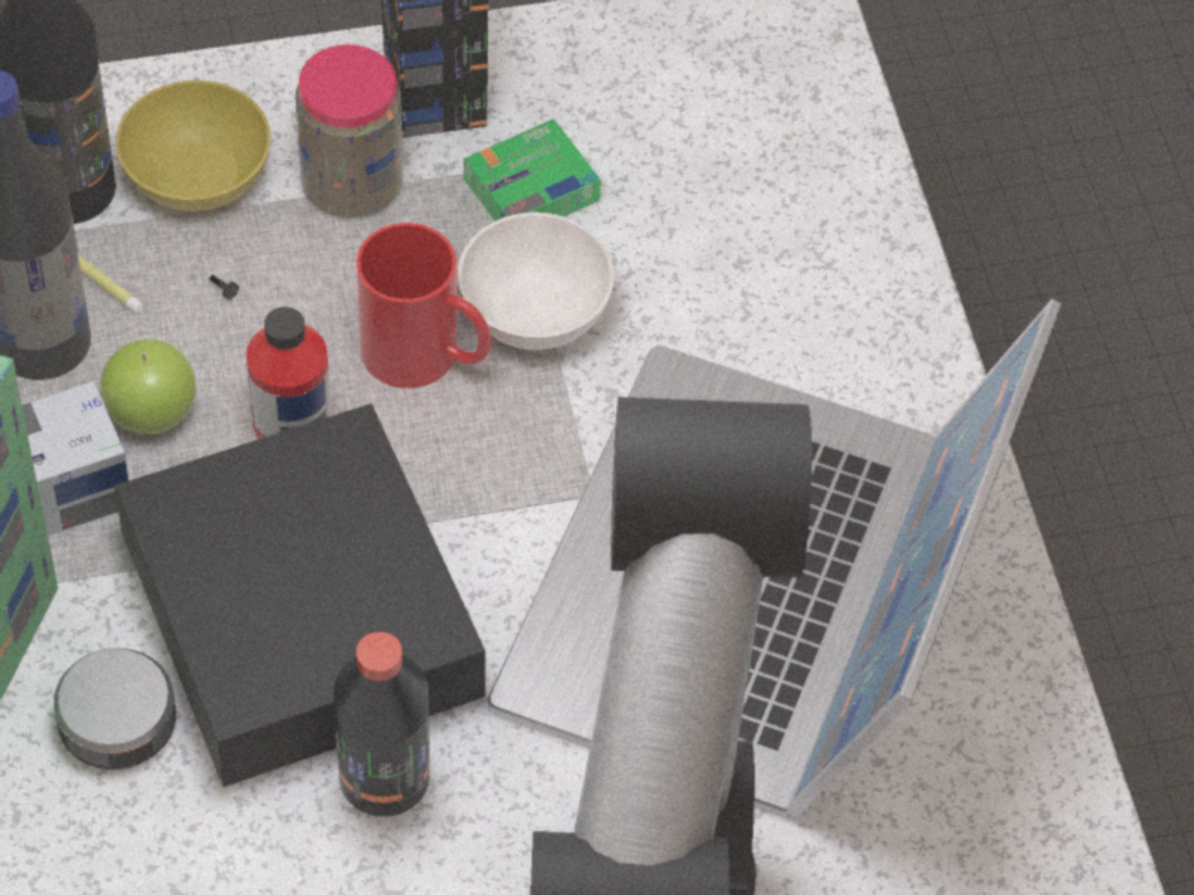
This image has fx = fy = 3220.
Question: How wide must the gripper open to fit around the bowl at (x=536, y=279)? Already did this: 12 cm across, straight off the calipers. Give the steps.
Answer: Actual size ≈ 12.0 cm (your figure)
So the width is 12.0 cm.
